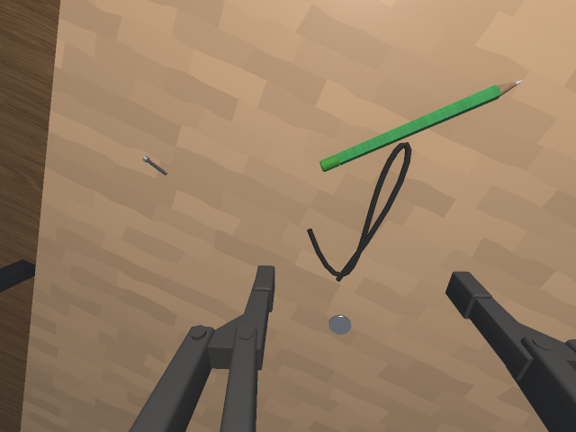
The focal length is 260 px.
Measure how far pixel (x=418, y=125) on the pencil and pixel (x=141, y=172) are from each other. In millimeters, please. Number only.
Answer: 214
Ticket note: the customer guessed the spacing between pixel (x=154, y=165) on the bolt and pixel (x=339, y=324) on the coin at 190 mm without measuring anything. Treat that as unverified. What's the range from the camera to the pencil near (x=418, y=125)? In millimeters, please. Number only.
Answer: 169
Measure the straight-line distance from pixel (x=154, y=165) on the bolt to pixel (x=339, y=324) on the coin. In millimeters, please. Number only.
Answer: 208
